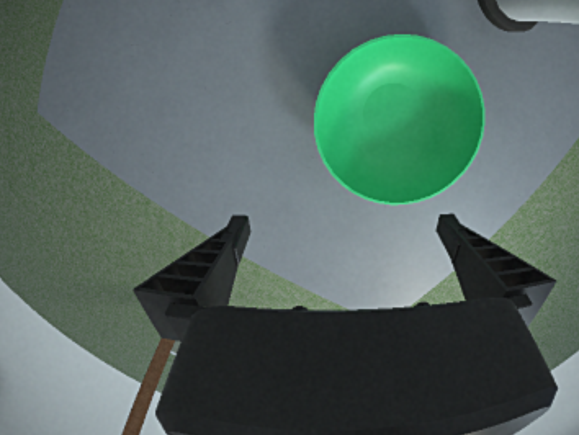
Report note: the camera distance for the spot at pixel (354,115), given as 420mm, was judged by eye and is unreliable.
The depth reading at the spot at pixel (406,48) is 230mm.
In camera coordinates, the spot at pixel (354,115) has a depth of 301mm.
